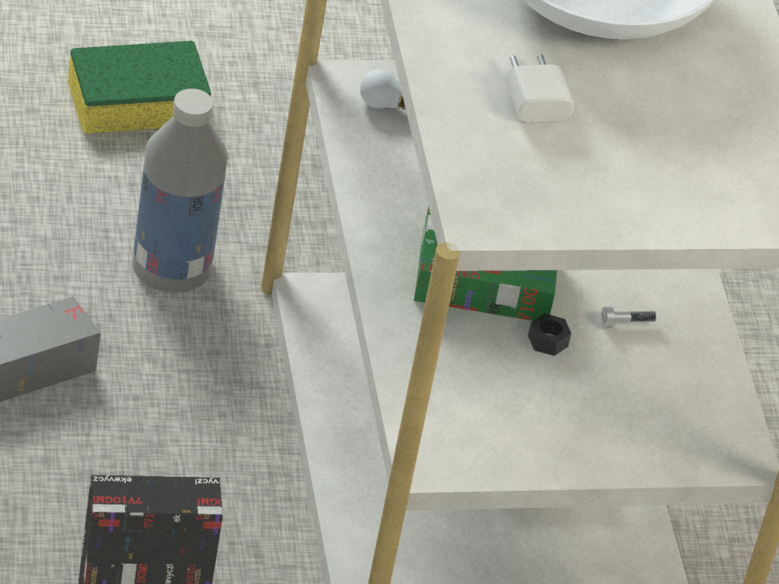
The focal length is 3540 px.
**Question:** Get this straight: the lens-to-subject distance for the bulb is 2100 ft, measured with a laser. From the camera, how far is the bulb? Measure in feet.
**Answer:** About 8.6 ft, going by the photo. Is 2100 ft a typo?

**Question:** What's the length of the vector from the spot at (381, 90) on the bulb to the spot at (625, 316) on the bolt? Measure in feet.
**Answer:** 0.9 ft

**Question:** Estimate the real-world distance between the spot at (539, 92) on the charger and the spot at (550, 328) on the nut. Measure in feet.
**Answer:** 0.8 ft

